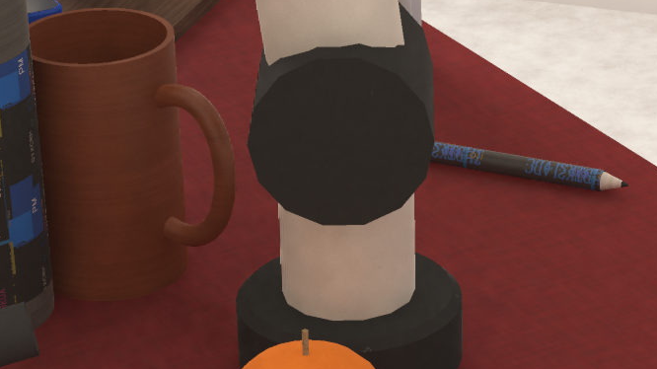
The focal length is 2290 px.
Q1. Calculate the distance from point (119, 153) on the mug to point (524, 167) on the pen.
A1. 228 mm

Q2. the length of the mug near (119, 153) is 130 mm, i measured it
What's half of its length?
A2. 65 mm

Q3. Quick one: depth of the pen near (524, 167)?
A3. 1138 mm

